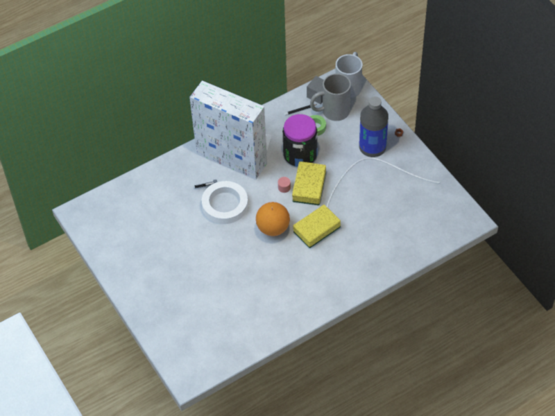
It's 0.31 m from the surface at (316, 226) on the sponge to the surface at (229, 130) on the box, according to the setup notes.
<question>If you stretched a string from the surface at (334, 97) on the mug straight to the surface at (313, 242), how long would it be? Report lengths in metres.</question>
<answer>0.39 m</answer>
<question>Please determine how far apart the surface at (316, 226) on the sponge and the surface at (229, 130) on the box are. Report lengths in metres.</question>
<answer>0.31 m</answer>
